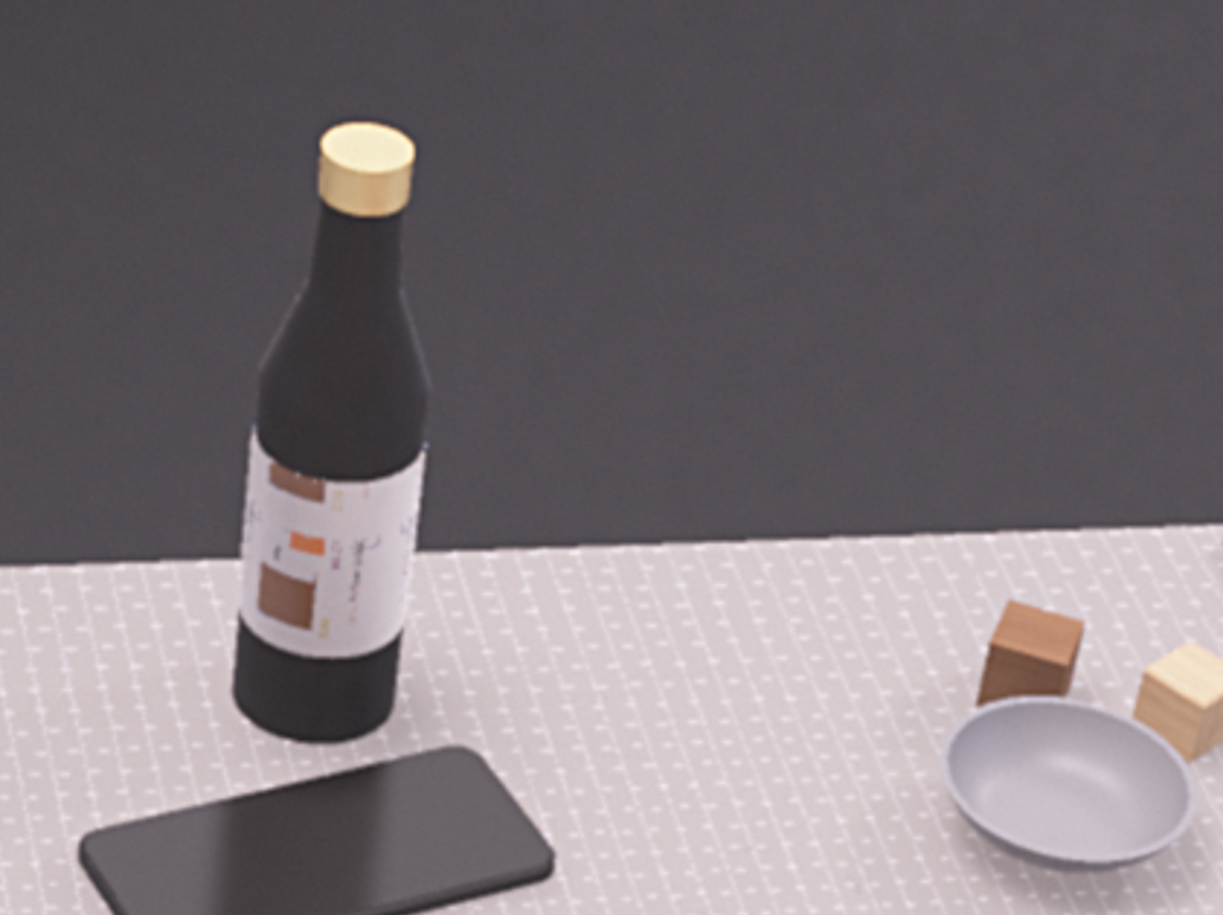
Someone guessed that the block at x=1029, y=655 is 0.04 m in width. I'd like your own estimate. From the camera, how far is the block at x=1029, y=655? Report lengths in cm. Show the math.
Real span ≈ 3.3 cm
Edge pixels: (989, 652), (1074, 673)
Span in the image = √((1074 - 989)² + (673 - 652)²) = 88 px
Focal length ≈ 4330 px
Depth = focal length · real span / span in the image = 4330 · 3.3 / 88 = 162.4 cm
